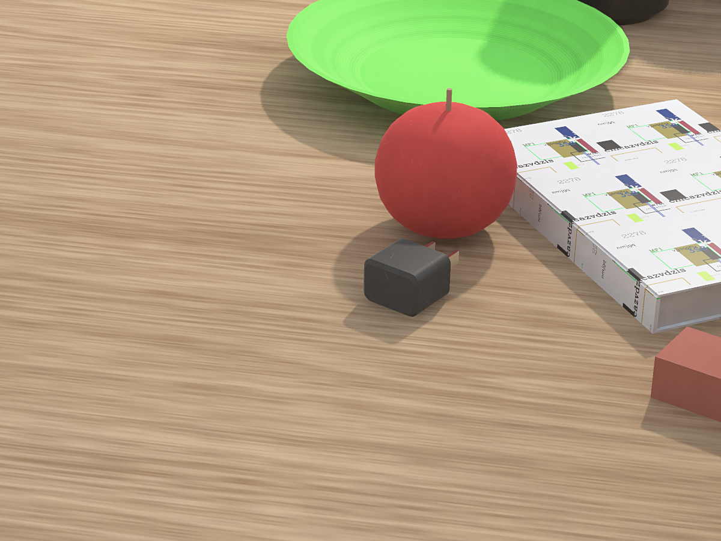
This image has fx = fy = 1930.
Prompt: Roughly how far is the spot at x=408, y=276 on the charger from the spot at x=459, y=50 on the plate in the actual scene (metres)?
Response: Around 0.29 meters, point to point.

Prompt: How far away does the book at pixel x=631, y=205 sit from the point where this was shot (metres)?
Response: 0.876 meters.

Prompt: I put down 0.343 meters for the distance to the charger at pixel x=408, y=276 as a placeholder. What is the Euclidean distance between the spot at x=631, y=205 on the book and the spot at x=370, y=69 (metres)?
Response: Around 0.221 meters.

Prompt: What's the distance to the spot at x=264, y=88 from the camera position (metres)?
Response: I'd estimate 1.031 meters.

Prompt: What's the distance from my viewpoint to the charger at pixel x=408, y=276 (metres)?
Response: It's about 0.812 meters away.

